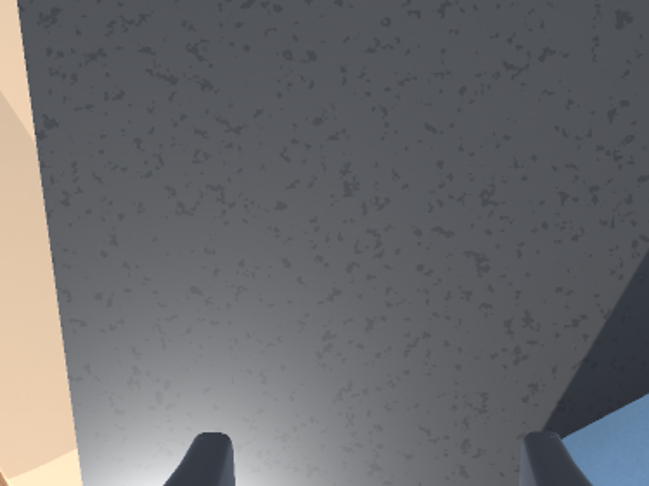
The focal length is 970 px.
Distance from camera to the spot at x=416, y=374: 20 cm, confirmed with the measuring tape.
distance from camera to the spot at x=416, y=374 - 20 cm
